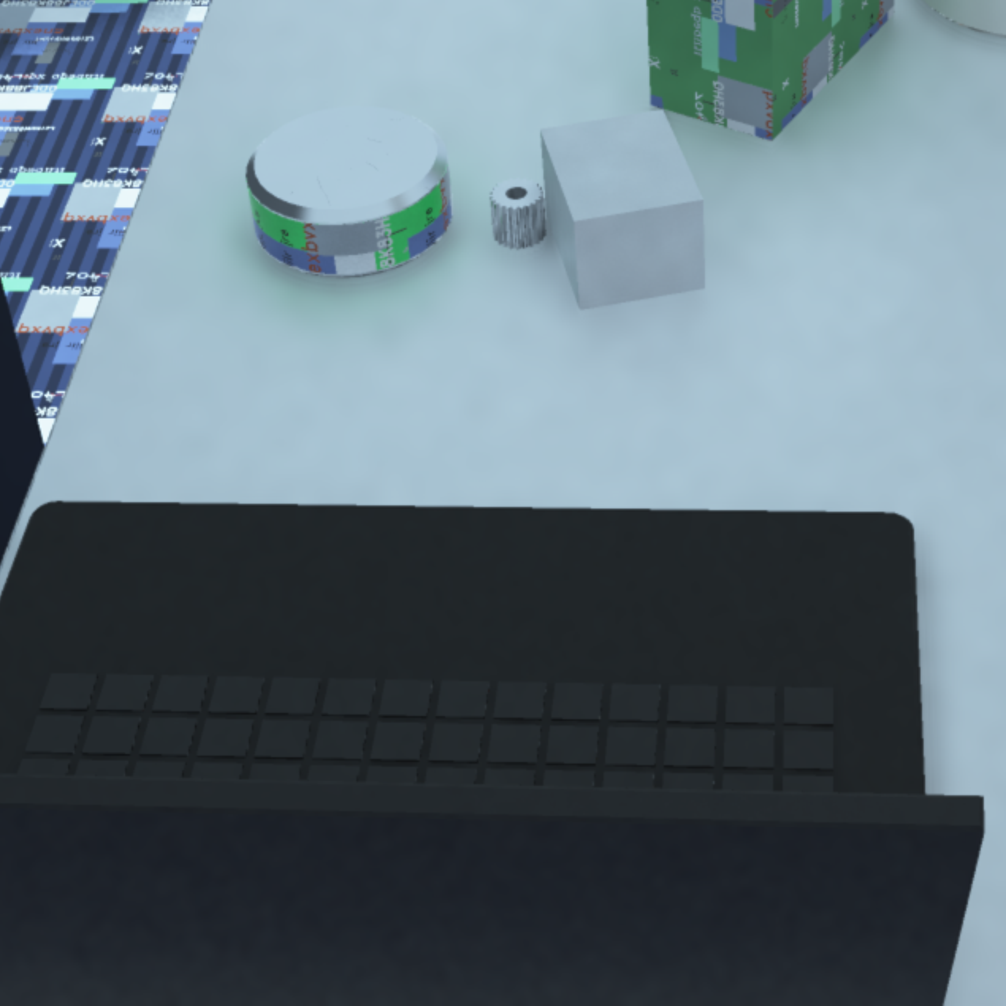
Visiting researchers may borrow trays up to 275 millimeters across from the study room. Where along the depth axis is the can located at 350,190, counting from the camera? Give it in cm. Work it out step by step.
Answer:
True size ≈ 8.3 cm
Opposite edges: (251, 208), (449, 175)
Apparent size = √((449 − 251)² + (208 − 175)²) = 201 px
Focal length ≈ 2380 px
Depth = focal length × true size ÷ apparent size = 2380 × 8.3 ÷ 201 = 98.3 cm
